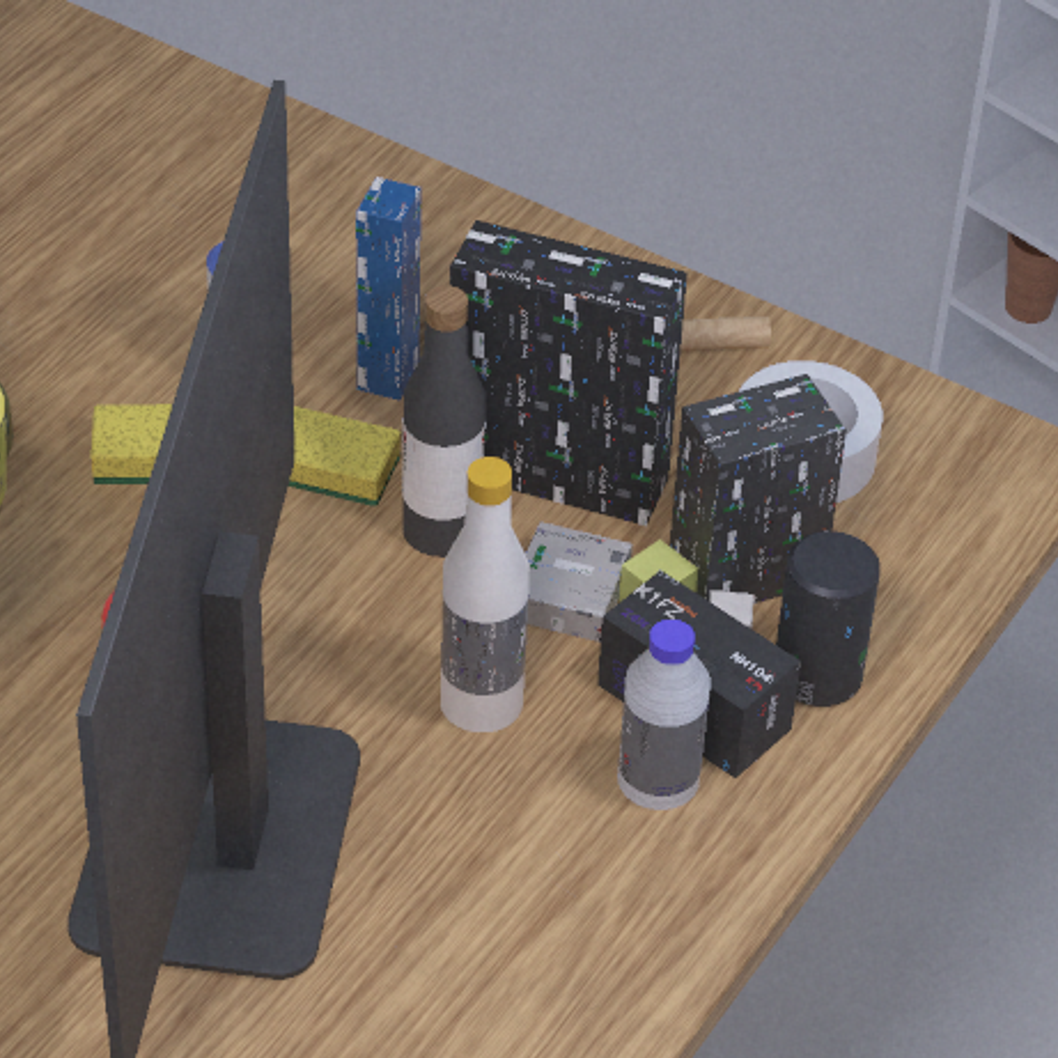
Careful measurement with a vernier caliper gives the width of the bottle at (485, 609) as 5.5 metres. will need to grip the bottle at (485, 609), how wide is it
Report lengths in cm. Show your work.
5.5 metres can't be right, so I'll go by the picture.
Distance from the camera: about 221.7 cm
Endpoints: (445, 592), (527, 596)
Span in the image = sqrt((527 - 445)^2 + (596 - 592)^2) = 82 px
Focal length: about 3220 px
Actual span = distance from the camera * span in the image / focal length = 221.7 * 82 / 3220 = 5.6 cm
